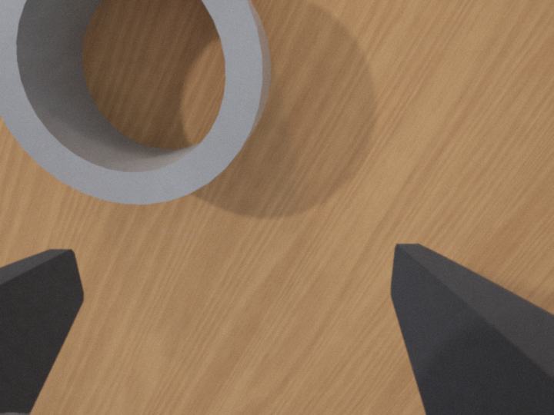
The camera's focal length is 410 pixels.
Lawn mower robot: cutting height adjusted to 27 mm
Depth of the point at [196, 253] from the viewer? Maybe 224 mm.
